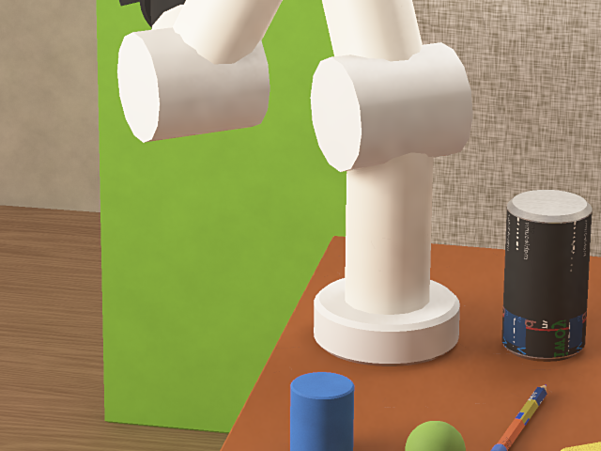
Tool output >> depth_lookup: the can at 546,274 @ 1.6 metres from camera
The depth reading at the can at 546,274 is 1.6 metres.
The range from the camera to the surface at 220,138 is 2.8 metres.
